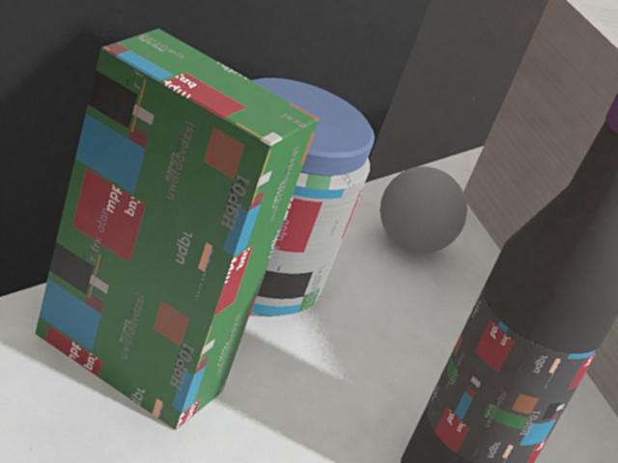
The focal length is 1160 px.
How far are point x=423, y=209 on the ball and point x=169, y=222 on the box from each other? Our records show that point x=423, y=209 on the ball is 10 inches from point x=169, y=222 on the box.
10 inches
